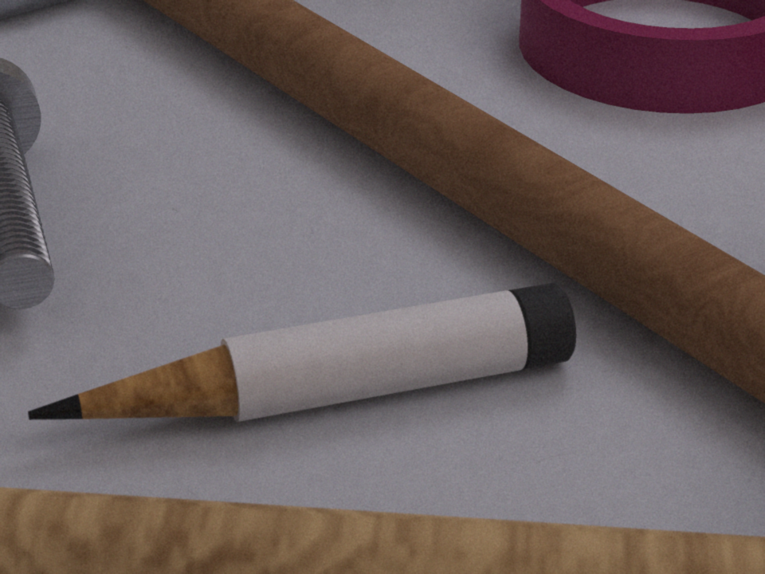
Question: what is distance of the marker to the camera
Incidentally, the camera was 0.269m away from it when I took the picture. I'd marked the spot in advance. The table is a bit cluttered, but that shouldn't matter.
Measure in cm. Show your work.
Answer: Depth ≈ 26.9 cm (your figure)
Answer: 26.9 cm
